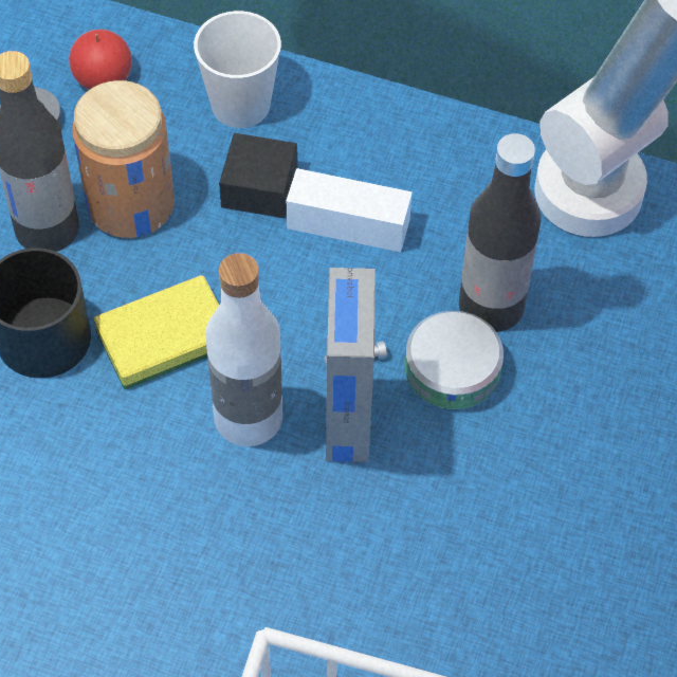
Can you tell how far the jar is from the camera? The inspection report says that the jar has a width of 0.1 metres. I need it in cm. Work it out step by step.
Physical size = 10.0 cm (as stated)
Endpoints: (78, 165), (168, 152)
Size in the image = sqrt((168 - 78)^2 + (165 - 152)^2) = 91 px
Focal length ≈ 1790 px
Depth = focal length * physical size / size in the image = 1790 * 10.0 / 91 = 196.7 cm
